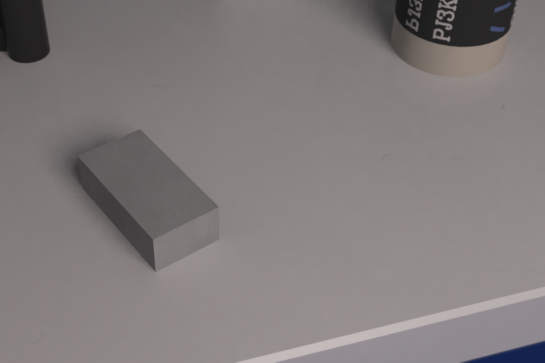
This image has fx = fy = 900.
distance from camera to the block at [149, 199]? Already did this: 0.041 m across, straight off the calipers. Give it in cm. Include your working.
Physical size = 4.1 cm (from the question)
Edges: (116, 226), (180, 169)
Size in pixels = √((180 − 116)² + (226 − 169)²) = 86 px
Depth = focal length × physical size / size in pixels = 900 × 4.1 / 86 = 42.9 cm
